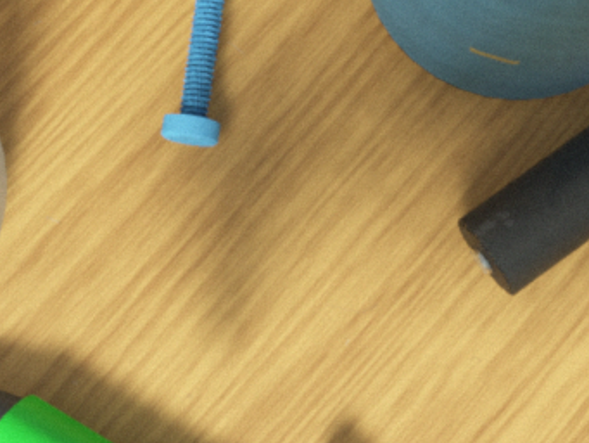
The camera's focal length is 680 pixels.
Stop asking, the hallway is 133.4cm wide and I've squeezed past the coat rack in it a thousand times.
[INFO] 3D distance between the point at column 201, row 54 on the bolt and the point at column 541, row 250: 7.8cm.
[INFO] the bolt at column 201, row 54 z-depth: 14.1cm.
